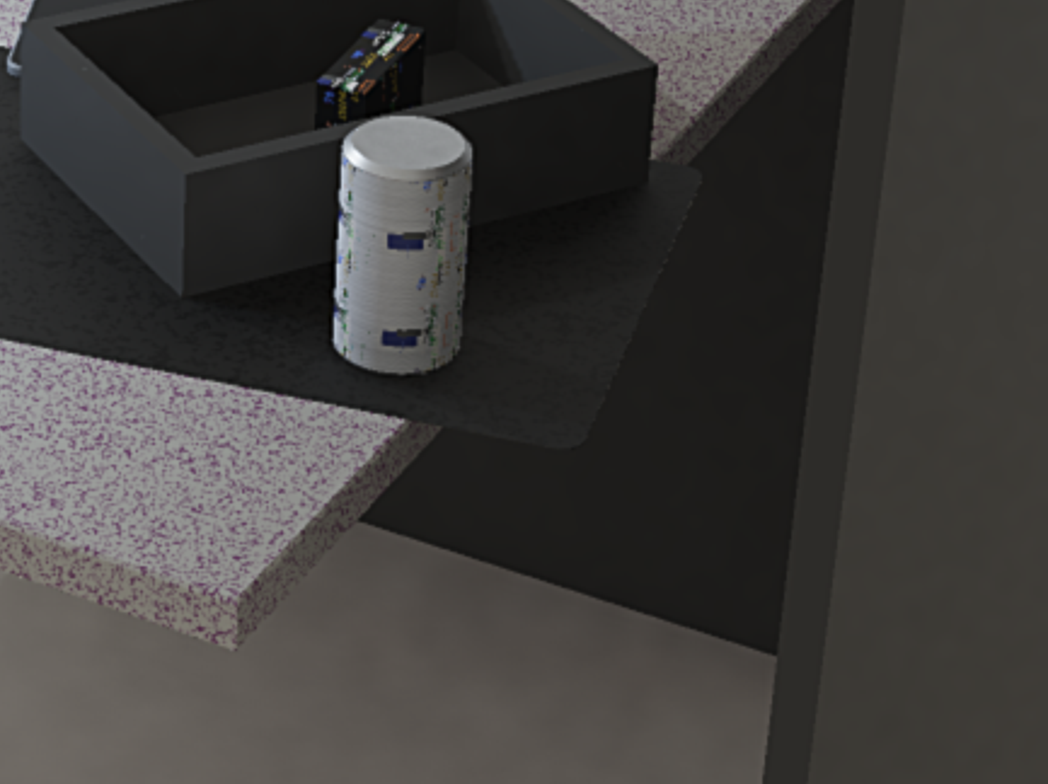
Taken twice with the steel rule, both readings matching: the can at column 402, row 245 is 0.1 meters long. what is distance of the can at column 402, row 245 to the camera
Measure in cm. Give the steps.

Real size ≈ 10.0 cm (as stated)
Opposite edges: (396, 376), (408, 118)
Apparent size = sqrt((408 - 396)^2 + (376 - 118)^2) = 258 px
Focal length ≈ 3670 px
Distance from the camera = focal length * real size / apparent size = 3670 * 10.0 / 258 = 142.2 cm
